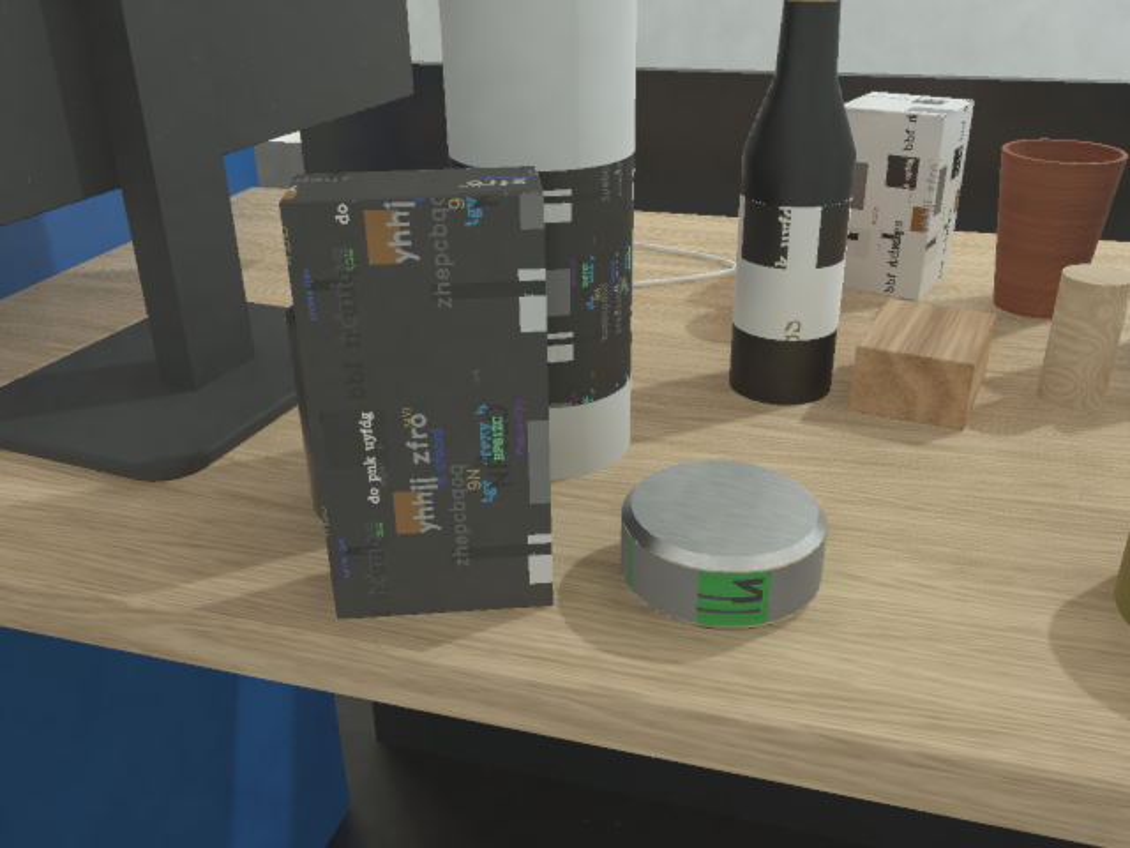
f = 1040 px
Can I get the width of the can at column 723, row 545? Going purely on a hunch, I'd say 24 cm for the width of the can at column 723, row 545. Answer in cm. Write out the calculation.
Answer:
Depth ≈ 41.9 cm
Edges: (622, 545), (825, 545)
Size in the image = 825 − 622 = 203 px
Physical size = depth × size in the image / focal length = 41.9 × 203 / 1040 = 8.2 cm
